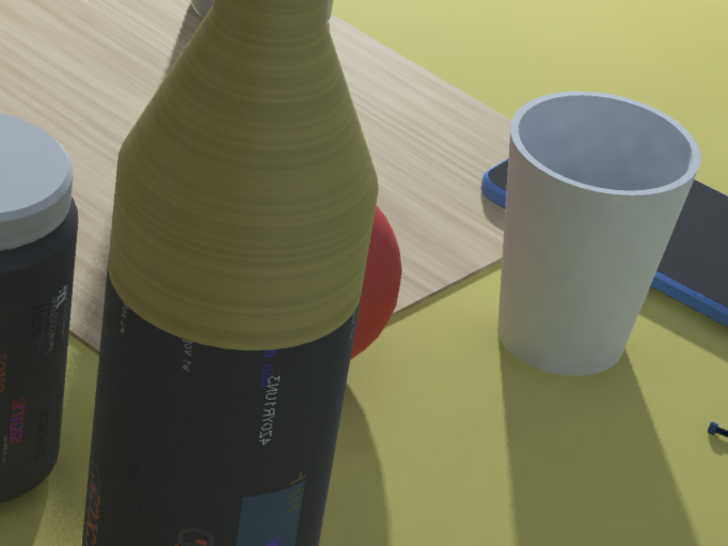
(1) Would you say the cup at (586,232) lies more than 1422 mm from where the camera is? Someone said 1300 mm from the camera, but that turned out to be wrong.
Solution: No
